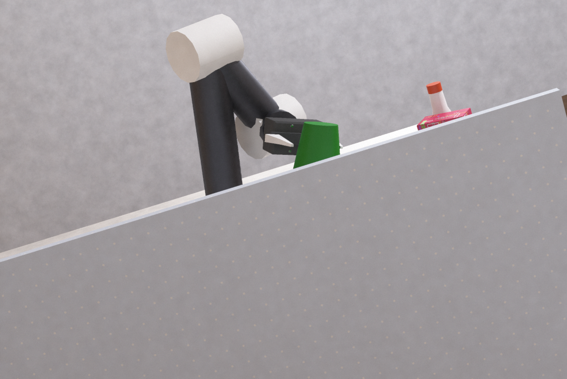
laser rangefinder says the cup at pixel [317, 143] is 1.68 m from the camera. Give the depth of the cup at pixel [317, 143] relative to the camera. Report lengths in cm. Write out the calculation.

Distance from the camera = 168.0 cm (as stated)
Answer: 168.0 cm
